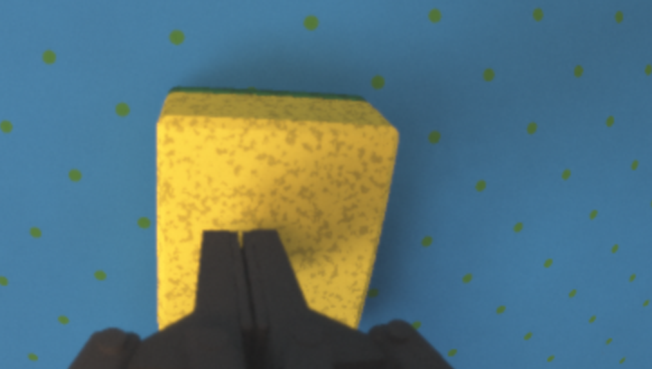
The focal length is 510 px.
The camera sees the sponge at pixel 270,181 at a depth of 12 cm.
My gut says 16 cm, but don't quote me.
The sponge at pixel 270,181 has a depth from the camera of 12 cm.
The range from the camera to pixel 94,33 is 12 cm.
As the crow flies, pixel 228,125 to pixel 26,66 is 7 cm.
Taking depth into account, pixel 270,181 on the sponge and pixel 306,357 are 5 cm apart.
